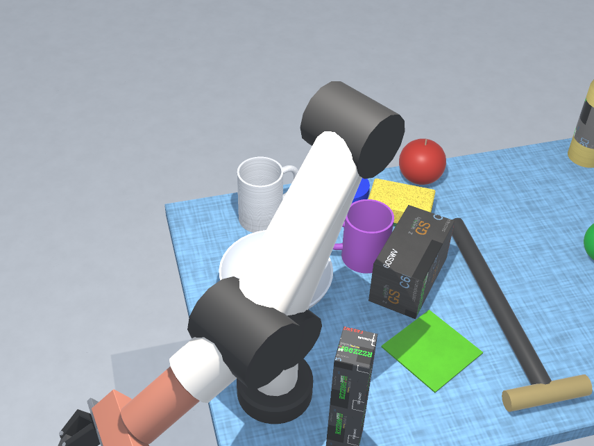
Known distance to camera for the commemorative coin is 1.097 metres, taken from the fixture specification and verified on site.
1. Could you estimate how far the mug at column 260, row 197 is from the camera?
about 1.195 metres
